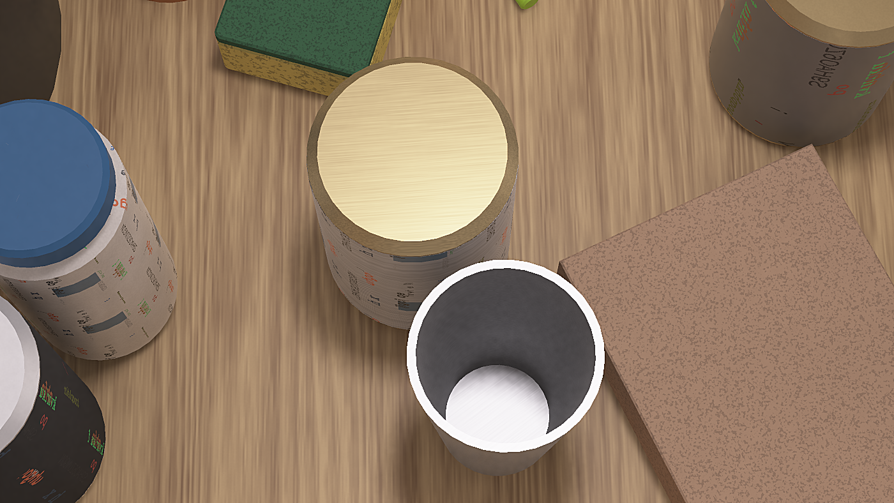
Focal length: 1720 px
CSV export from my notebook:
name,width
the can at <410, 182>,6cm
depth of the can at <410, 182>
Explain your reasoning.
Physical span: about 6.0 cm (from the question)
Endpoints: (317, 213), (518, 166)
Apparent span = sqrt((518 - 317)^2 + (213 - 166)^2) = 206 px
Depth = focal length * physical span / apparent span = 1720 * 6.0 / 206 = 50.1 cm
